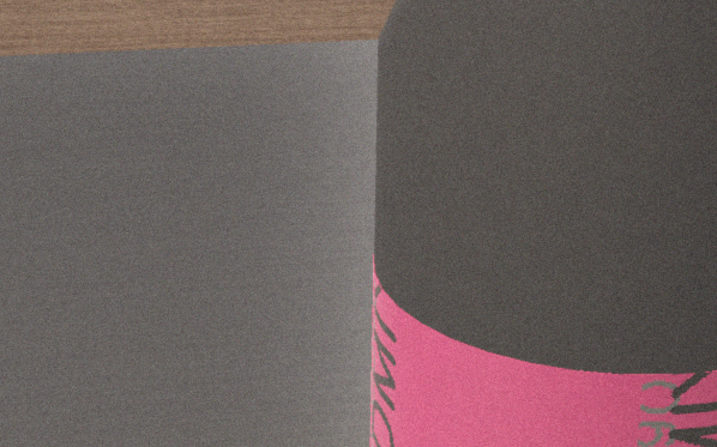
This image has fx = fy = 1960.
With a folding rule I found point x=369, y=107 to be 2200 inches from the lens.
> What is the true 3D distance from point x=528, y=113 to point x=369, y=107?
About 22.2 inches, straight-line.
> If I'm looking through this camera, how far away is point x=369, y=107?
Roughly 32.6 inches. The 2200 inches figure must have the wrong number or unit.
